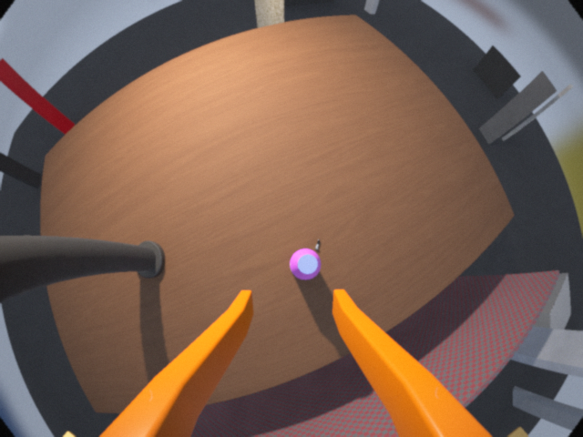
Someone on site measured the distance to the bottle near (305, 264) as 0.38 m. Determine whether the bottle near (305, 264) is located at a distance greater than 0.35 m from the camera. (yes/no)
Yes
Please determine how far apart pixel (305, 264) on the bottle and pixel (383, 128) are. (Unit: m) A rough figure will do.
Around 0.53 m
